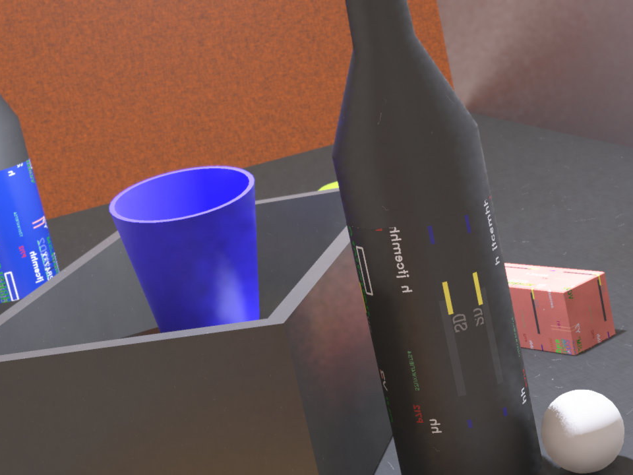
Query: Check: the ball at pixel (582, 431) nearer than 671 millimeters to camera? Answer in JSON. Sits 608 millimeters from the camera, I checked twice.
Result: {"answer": true}
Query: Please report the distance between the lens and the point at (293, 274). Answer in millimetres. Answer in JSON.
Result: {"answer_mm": 837}
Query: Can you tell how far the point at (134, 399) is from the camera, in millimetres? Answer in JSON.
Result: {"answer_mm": 609}
